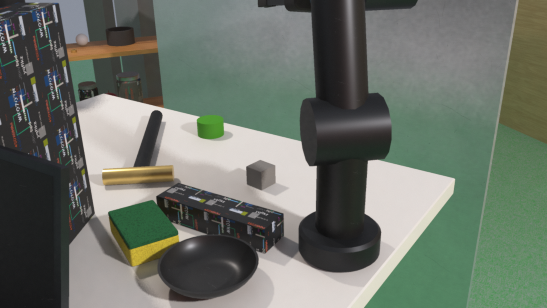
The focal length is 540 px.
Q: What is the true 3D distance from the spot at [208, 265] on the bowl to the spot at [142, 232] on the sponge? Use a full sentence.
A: The straight-line distance between the spot at [208, 265] on the bowl and the spot at [142, 232] on the sponge is 9.5 cm.
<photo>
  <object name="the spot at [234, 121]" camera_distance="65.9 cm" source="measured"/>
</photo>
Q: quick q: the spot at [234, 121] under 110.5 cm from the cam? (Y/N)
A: Y
